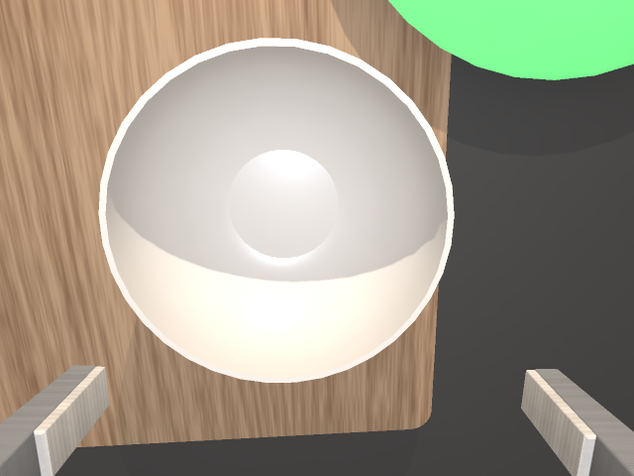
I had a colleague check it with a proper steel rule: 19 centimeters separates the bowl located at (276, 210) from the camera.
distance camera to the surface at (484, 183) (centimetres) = 19
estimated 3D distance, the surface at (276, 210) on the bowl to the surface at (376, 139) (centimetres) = 5
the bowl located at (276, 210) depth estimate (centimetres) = 19
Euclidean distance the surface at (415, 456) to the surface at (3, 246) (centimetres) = 23
